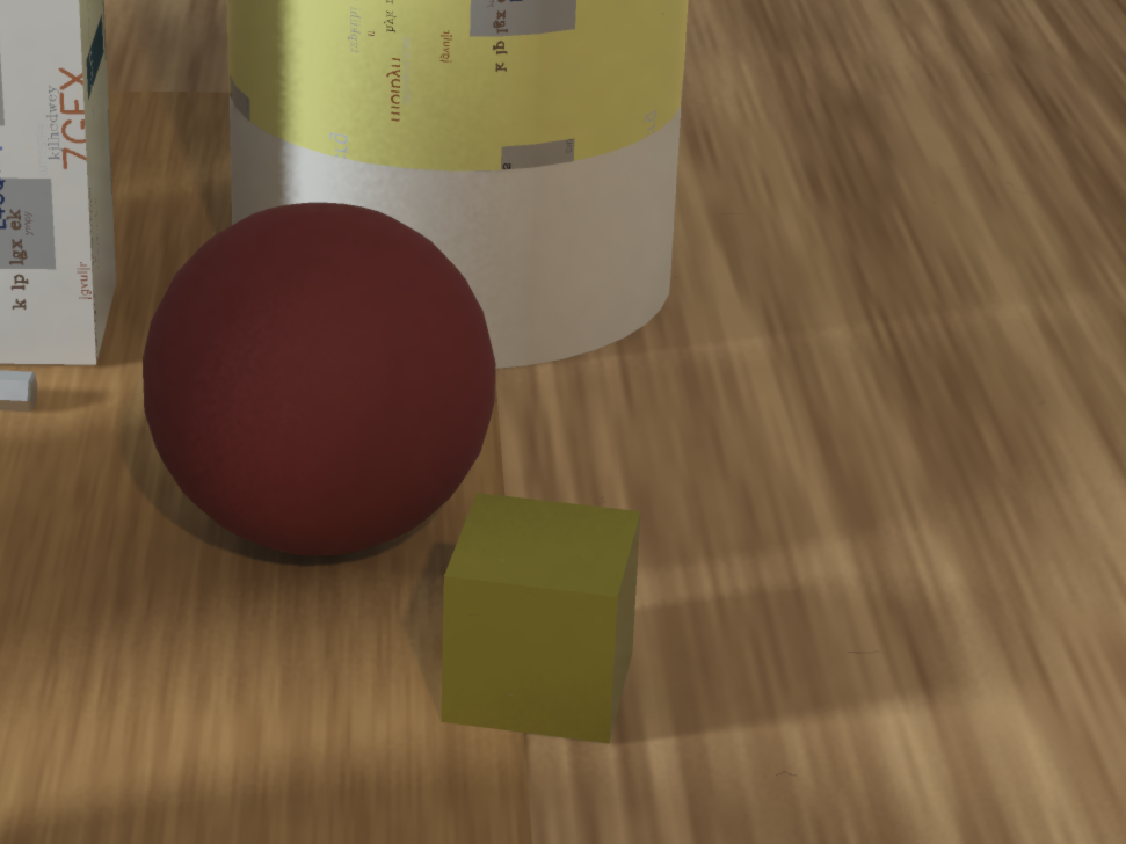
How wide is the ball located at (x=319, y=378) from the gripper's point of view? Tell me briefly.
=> Around 55 mm across.
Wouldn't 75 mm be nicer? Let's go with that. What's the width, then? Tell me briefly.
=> I'd put it at 55 mm.
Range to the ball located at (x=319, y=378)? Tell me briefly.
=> 393 mm or so.
